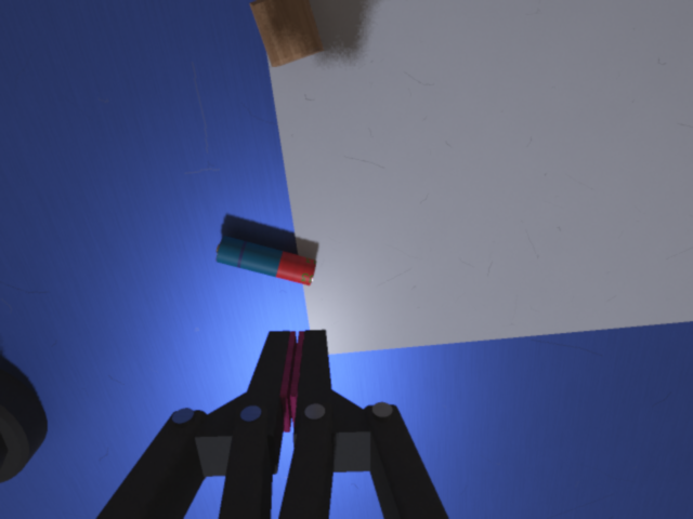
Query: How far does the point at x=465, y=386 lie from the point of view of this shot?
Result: Around 275 mm.
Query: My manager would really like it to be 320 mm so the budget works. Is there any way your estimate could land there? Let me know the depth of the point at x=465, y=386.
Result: Around 275 mm.
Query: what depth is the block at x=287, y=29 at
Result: Around 163 mm.
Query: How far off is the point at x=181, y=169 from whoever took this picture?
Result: Around 212 mm.
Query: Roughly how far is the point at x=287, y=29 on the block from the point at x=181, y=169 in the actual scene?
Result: Around 88 mm.
